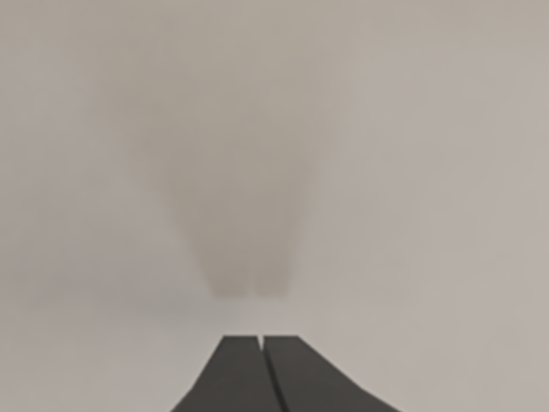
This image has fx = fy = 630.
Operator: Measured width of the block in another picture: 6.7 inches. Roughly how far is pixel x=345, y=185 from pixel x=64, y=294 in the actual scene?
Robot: The distance is about 2.1 inches.
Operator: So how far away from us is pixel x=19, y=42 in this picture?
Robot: 3.7 inches or so.
